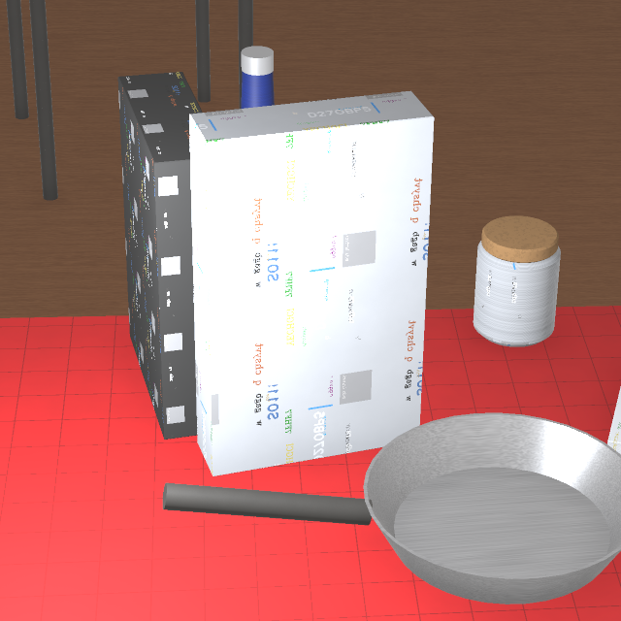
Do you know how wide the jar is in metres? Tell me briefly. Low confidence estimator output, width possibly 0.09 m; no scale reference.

For the jar, the width is 0.08 m.

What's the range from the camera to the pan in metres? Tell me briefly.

Along the camera's viewing axis, the pan is 1.62 m out.

